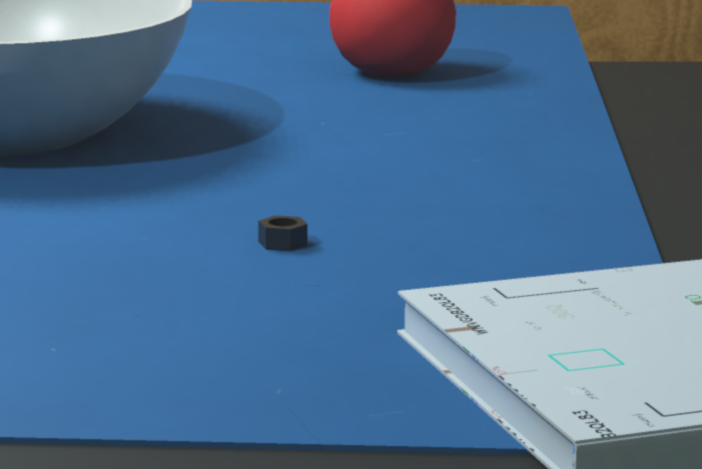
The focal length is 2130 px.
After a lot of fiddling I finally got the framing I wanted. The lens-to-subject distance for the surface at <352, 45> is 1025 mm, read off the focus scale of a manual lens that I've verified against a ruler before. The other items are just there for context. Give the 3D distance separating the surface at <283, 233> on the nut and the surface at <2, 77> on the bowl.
about 148 mm

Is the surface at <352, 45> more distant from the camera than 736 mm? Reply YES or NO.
YES

